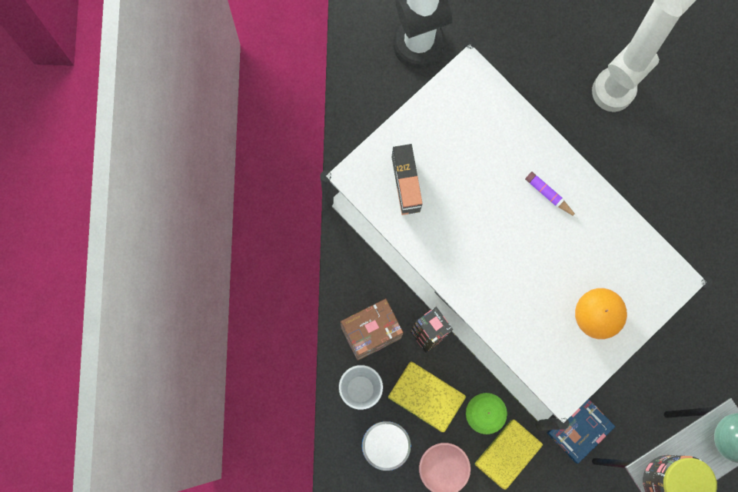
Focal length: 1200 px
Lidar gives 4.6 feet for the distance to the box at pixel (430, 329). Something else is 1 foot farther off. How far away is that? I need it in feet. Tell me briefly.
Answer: Going by the figure you gave, it's 5.6 feet.
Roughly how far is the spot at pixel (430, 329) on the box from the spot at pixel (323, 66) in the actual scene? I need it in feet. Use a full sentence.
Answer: Between the spot at pixel (430, 329) on the box and the spot at pixel (323, 66), the distance is 3.5 feet.
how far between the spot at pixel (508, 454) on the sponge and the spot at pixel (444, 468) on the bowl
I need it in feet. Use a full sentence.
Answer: As the crow flies, the spot at pixel (508, 454) on the sponge to the spot at pixel (444, 468) on the bowl is 0.3 feet.
